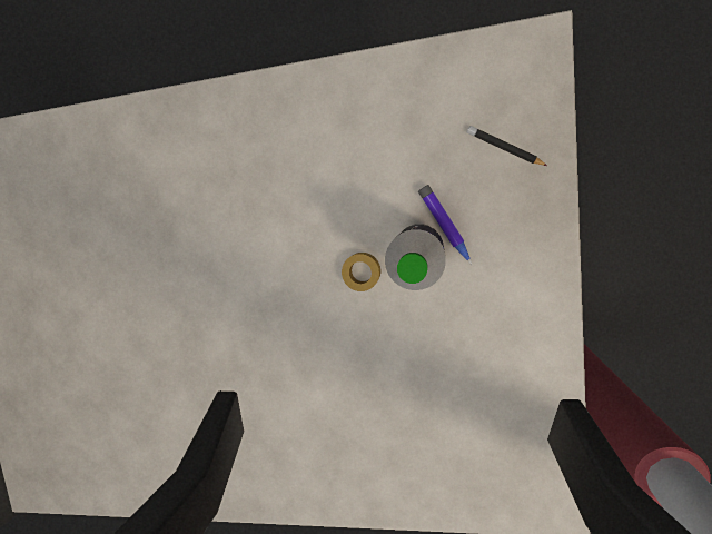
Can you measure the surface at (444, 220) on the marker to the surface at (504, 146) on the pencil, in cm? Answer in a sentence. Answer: A straight line from the surface at (444, 220) on the marker to the surface at (504, 146) on the pencil would be 12.1 centimeters long.
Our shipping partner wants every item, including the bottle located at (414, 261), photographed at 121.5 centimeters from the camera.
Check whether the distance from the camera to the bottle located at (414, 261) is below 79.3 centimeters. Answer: Yes.
